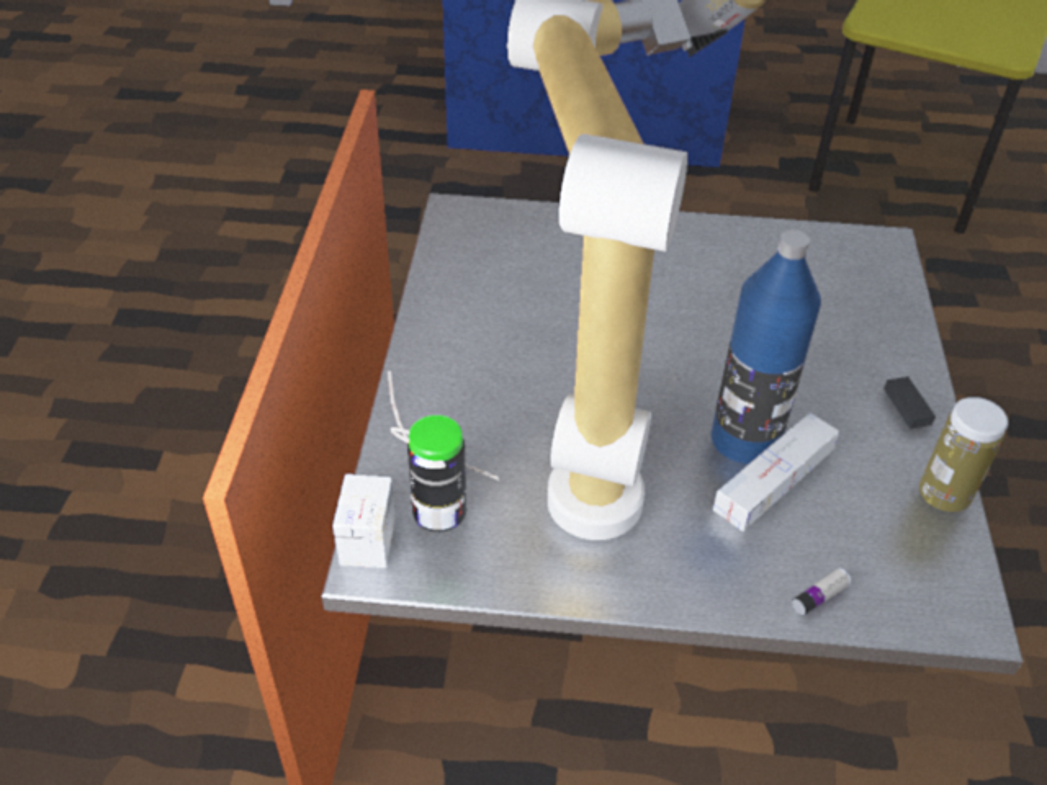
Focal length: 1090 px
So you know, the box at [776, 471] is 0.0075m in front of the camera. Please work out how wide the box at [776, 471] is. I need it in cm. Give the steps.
0.0075m can't be right, so I'll go by the picture.
Depth ≈ 129.1 cm
Endpoints: (763, 455), (791, 487)
Apparent size = sqrt((791 - 763)^2 + (487 - 455)^2) = 43 px
True size = depth * apparent size / focal length = 129.1 * 43 / 1090 = 5.1 cm
